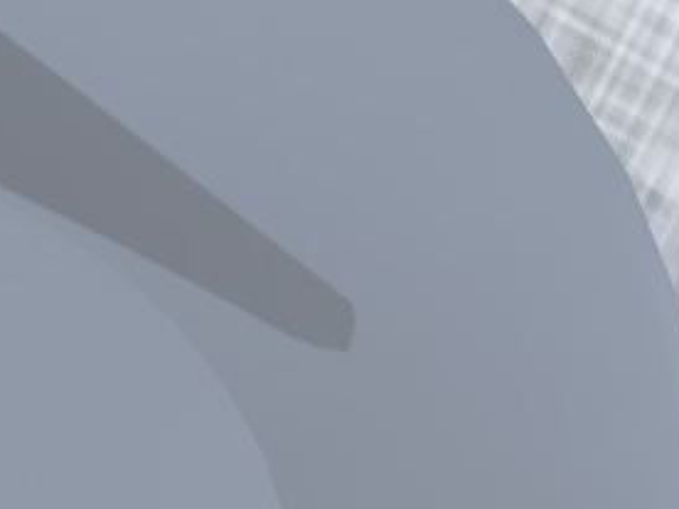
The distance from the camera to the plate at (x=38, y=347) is 0.113 meters.
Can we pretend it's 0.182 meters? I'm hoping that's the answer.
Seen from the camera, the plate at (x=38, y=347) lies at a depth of 0.113 meters.
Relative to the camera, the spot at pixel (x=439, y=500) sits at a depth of 0.122 meters.
